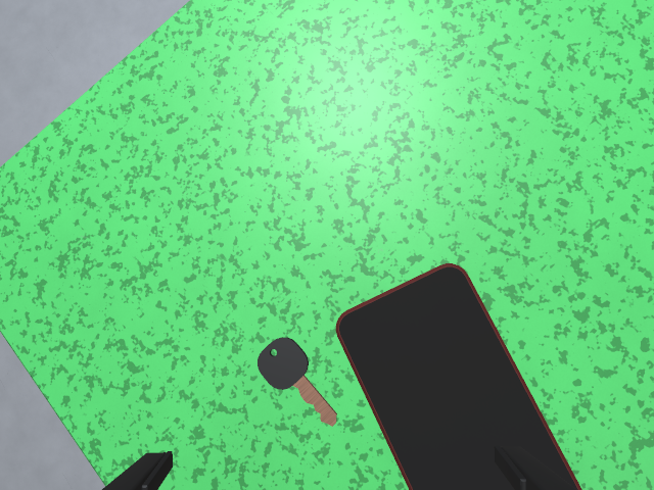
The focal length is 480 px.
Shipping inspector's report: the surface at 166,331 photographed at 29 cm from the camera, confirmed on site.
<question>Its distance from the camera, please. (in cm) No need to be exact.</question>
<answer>29 cm.</answer>
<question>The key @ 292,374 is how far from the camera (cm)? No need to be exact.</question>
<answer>27 cm.</answer>
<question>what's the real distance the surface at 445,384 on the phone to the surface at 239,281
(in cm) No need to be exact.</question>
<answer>13 cm.</answer>
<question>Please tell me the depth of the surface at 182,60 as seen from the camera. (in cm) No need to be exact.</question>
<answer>31 cm.</answer>
